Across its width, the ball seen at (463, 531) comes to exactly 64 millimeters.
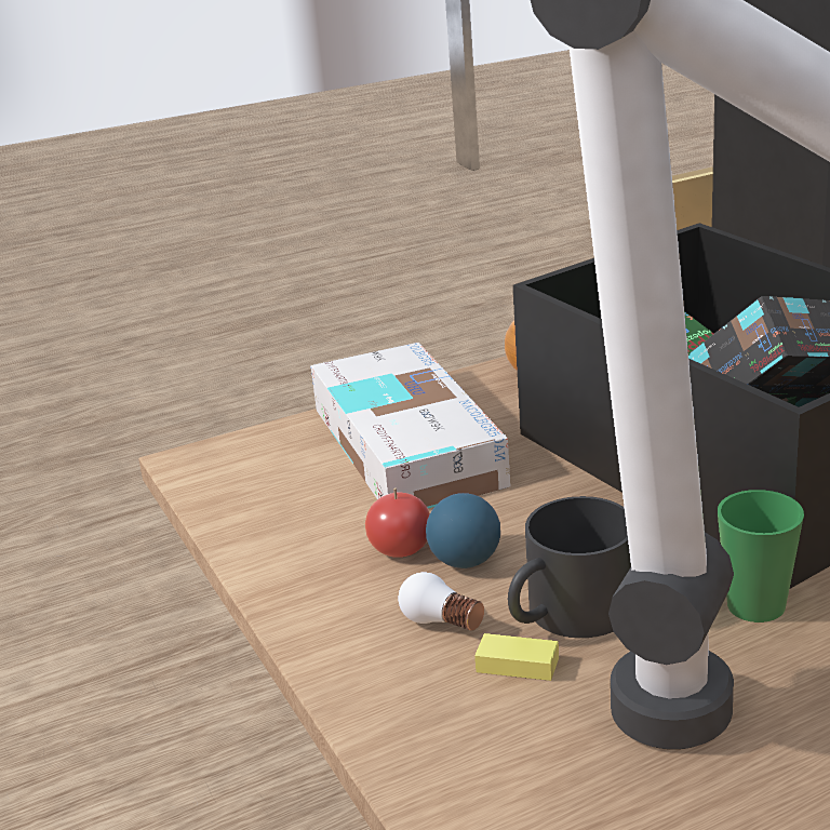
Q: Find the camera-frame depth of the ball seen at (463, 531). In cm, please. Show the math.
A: True size = 6.4 cm (from the question)
Opposite edges: (437, 557), (489, 505)
Apparent size = √((489 - 437)² + (557 - 505)²) = 74 px
Focal length ≈ 1360 px
Depth = focal length × true size / apparent size = 1360 × 6.4 / 74 = 117.6 cm
